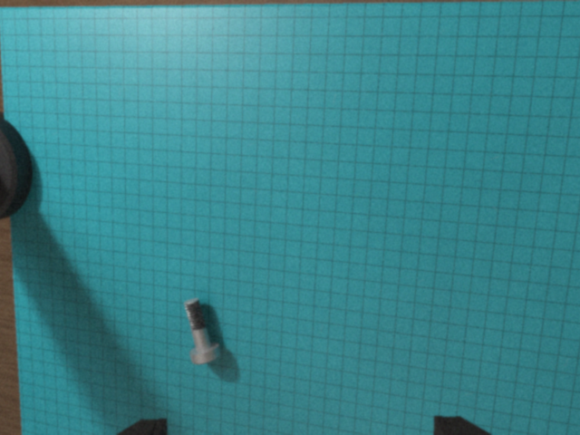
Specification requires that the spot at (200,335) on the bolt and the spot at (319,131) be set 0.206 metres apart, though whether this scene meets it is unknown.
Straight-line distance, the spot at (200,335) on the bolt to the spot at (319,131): 0.174 metres.
